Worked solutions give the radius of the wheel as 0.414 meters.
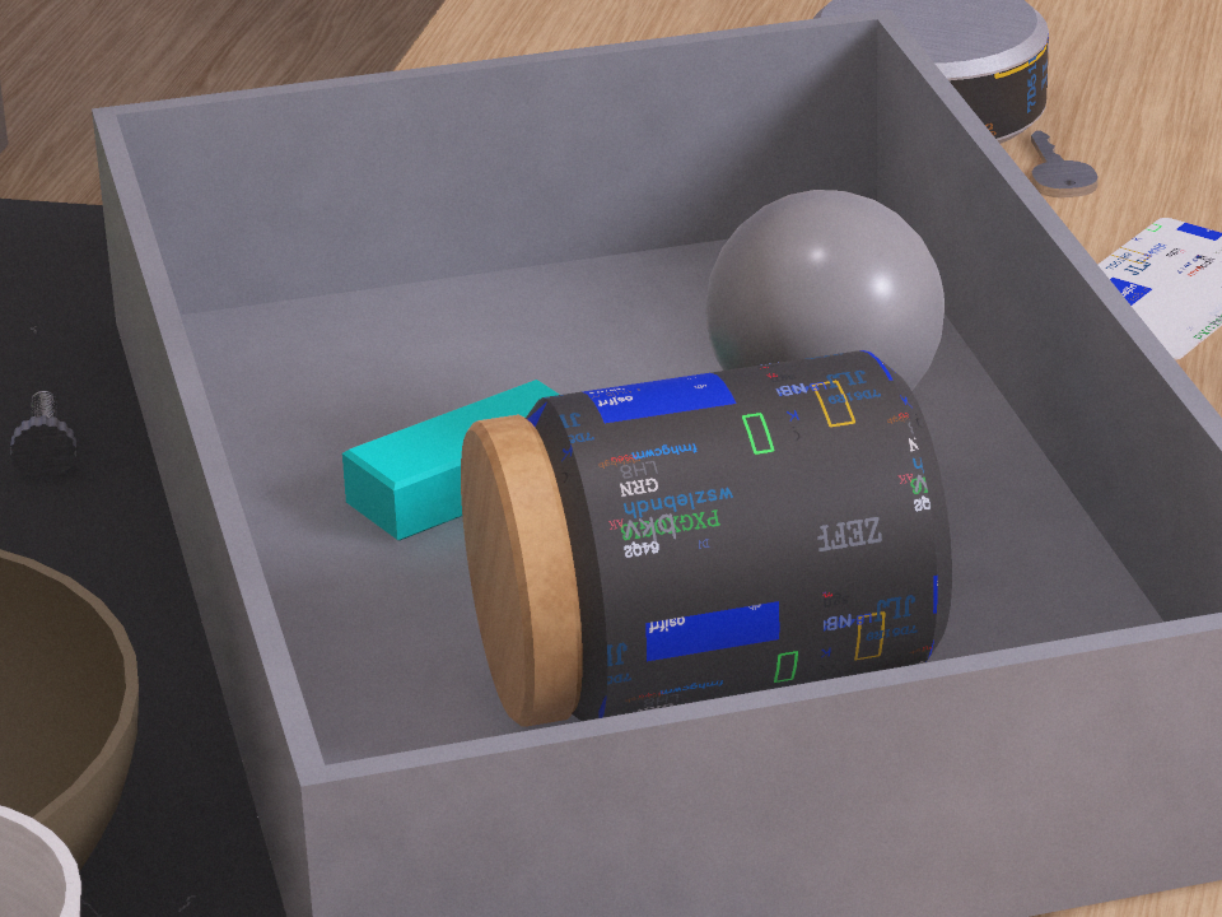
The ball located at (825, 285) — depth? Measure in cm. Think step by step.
True size ≈ 6.5 cm
Opposite edges: (711, 272), (944, 298)
Apparent size = sqrt((944 - 711)^2 + (298 - 272)^2) = 234 px
Focal length ≈ 3660 px
Distance from the camera = focal length * true size / apparent size = 3660 * 6.5 / 234 = 101.7 cm
